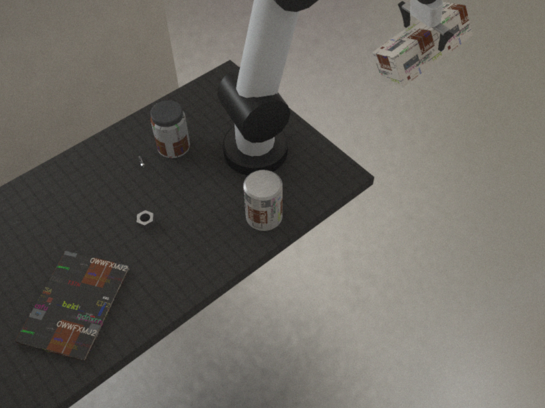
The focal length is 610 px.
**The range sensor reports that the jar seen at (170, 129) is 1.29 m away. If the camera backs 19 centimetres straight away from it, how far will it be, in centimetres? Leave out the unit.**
148

